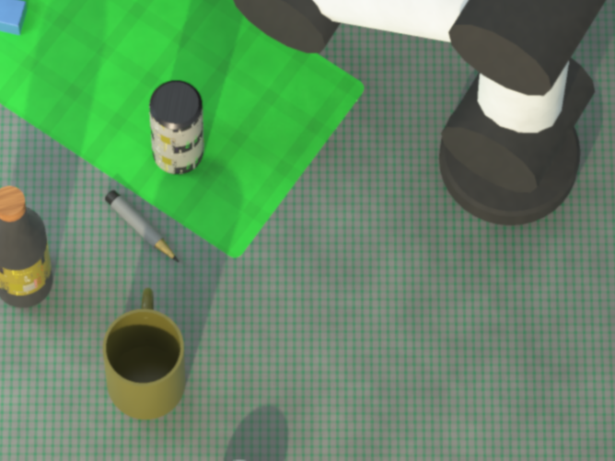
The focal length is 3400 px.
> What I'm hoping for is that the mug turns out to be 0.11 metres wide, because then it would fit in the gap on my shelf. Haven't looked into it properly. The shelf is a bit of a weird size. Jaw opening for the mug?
About 0.08 metres.
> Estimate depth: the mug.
About 3.41 metres.
